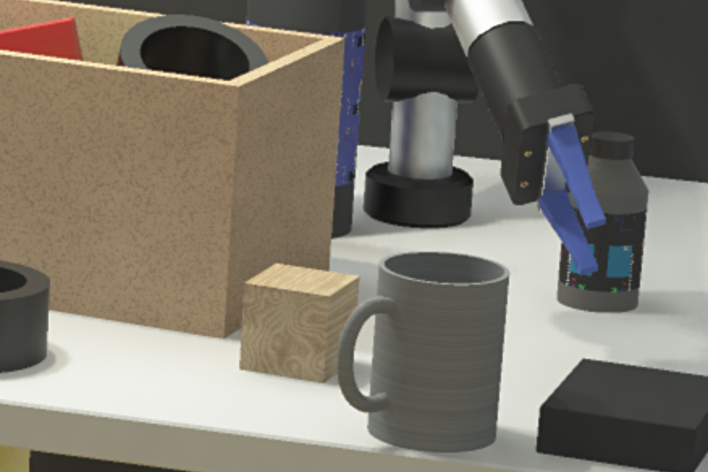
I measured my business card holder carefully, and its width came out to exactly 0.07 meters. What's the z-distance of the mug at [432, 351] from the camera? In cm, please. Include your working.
Physical size ≈ 10.1 cm
Edge pixels: (339, 343), (502, 357)
Size in the image = √((502 - 339)² + (357 - 343)²) = 164 px
Focal length ≈ 3380 px
Depth = focal length × physical size / size in the image = 3380 × 10.1 / 164 = 208.2 cm
